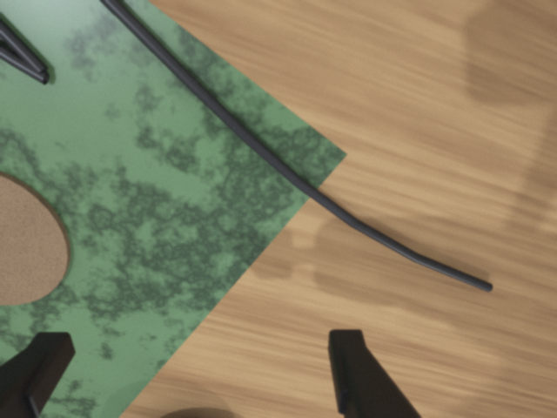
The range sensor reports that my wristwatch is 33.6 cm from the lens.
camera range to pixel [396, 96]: 19 cm.
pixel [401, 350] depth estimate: 26.6 cm.
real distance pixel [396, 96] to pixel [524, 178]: 8.6 cm.
